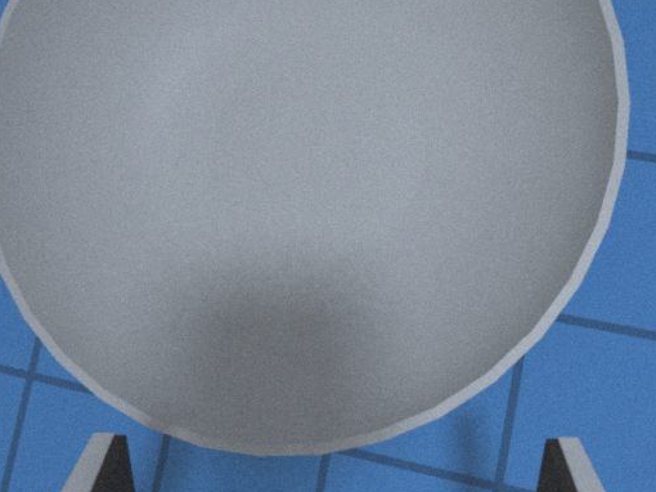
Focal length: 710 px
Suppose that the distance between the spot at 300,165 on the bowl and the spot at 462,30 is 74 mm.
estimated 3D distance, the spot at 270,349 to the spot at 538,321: 93 mm
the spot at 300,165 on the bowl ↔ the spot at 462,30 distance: 74 mm
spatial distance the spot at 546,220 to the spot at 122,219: 146 mm
